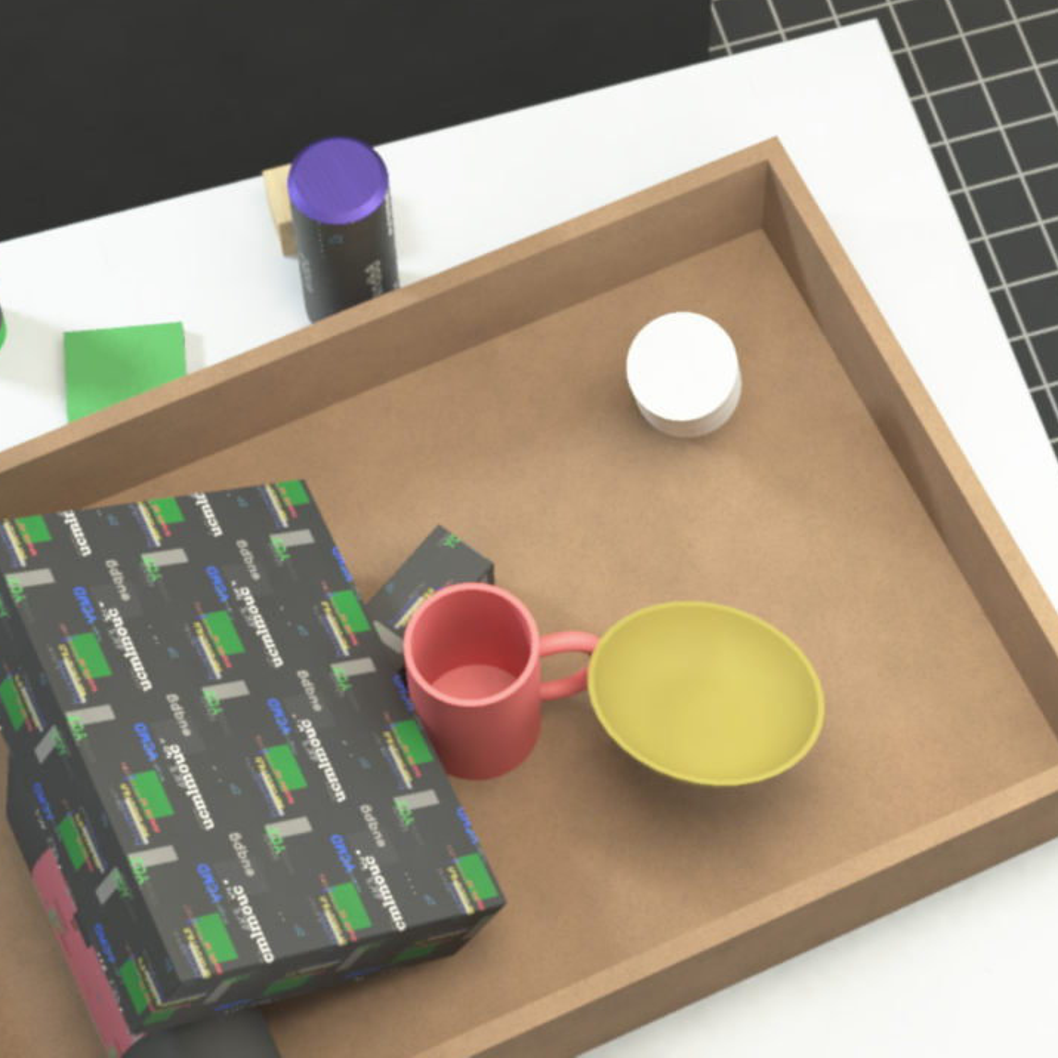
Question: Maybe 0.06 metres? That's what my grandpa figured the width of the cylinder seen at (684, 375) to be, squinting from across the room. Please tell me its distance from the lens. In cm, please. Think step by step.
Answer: True size ≈ 5.6 cm
Edges: (632, 390), (735, 360)
Apparent size = √((735 − 632)² + (390 − 360)²) = 107 px
Focal length ≈ 3550 px
Depth = focal length × true size / apparent size = 3550 × 5.6 / 107 = 185.8 cm
